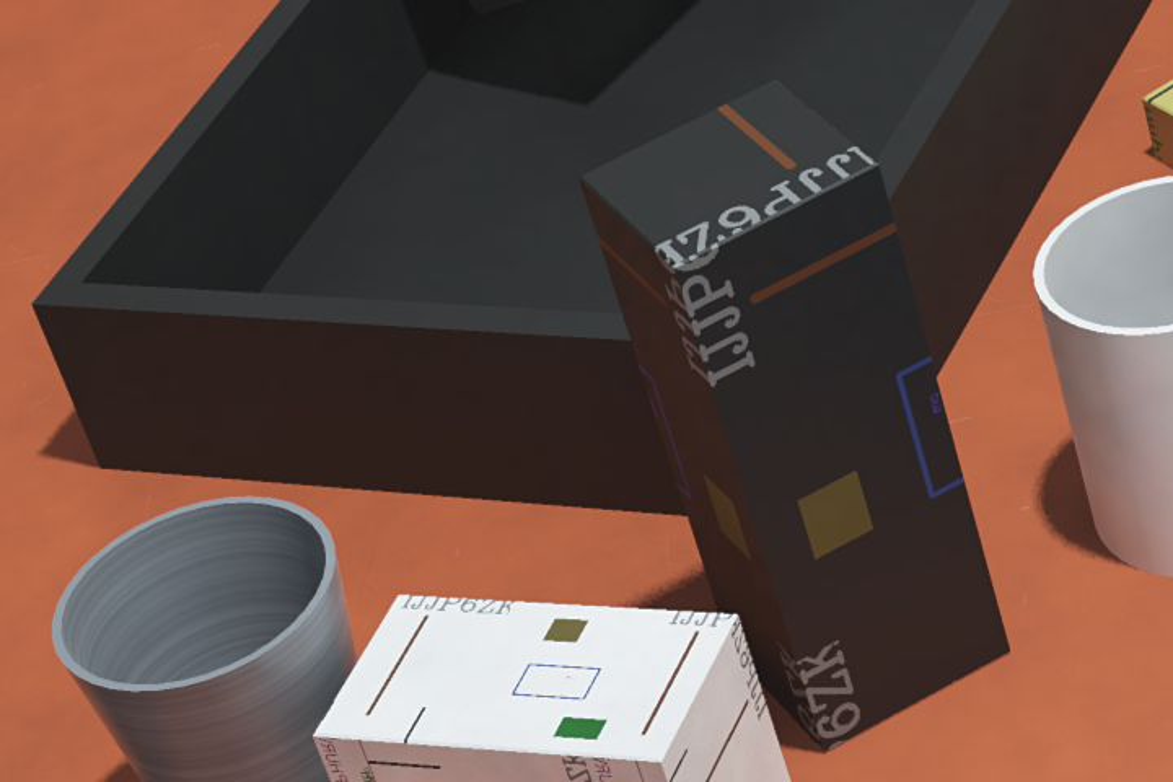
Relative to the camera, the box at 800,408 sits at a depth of 1.3 meters.
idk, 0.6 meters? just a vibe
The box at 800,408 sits 1.3 meters from the camera.
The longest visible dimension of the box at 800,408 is 0.2 meters.
